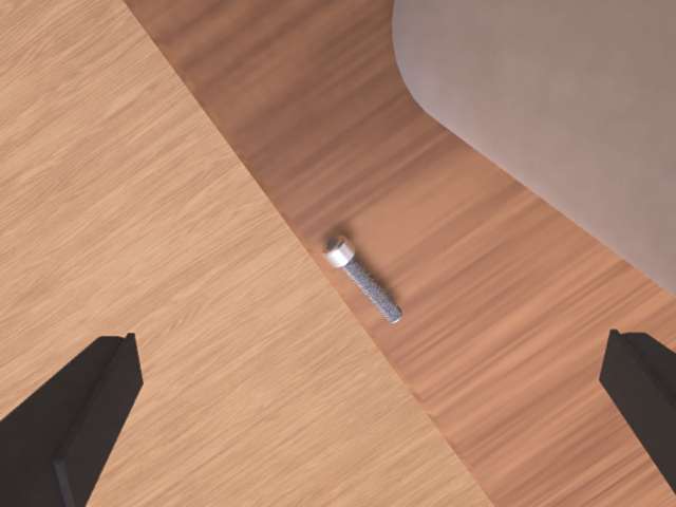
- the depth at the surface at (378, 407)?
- 1325 mm
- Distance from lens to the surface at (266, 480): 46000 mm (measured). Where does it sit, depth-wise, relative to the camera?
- That 46000 mm doesn't fit this picture. I'd estimate 1327 mm.
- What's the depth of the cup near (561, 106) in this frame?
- 63 mm
